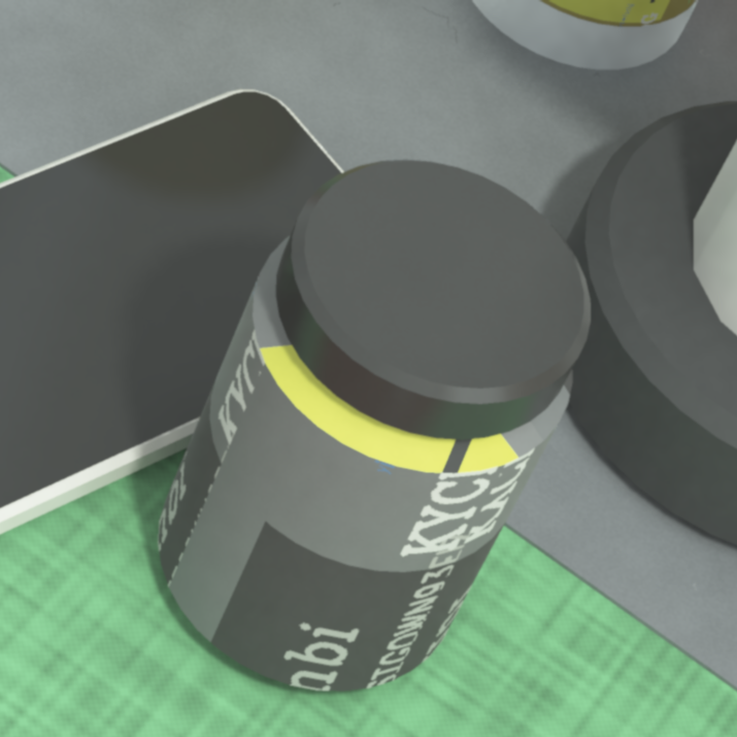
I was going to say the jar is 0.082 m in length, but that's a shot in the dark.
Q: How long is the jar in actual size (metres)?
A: About 0.11 m.
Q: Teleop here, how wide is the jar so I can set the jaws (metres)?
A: About 0.062 m.
